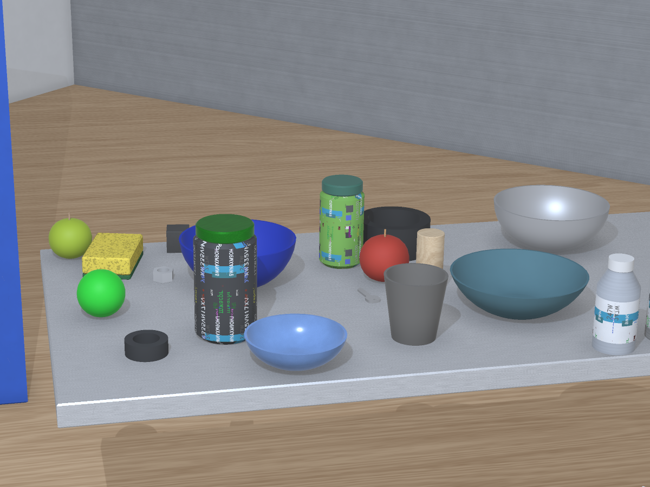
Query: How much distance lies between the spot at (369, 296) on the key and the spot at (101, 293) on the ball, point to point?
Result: 1.1 feet
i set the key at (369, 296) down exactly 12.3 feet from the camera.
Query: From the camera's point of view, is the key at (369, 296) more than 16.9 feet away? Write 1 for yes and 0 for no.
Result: 0
